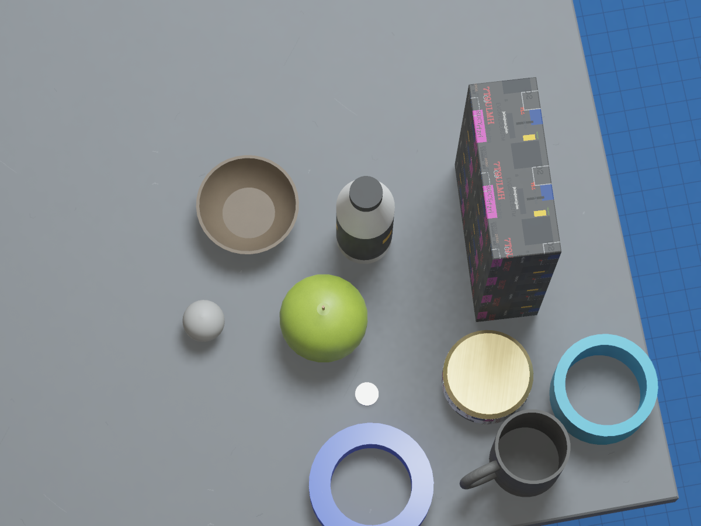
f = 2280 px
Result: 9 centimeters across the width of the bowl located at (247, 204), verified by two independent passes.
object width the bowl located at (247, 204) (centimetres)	9
